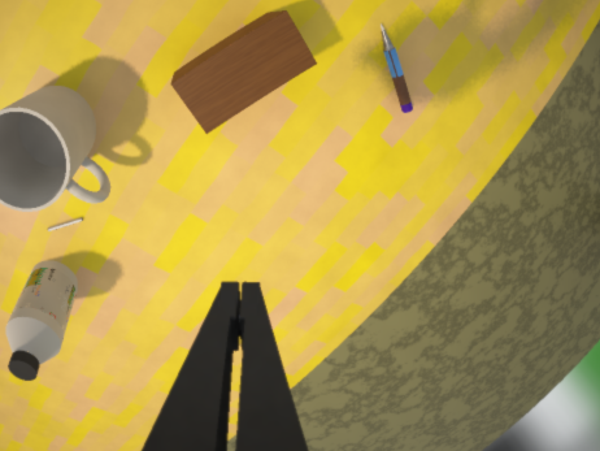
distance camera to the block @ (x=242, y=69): 276 mm
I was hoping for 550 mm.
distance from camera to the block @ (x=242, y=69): 276 mm
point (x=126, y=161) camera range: 358 mm
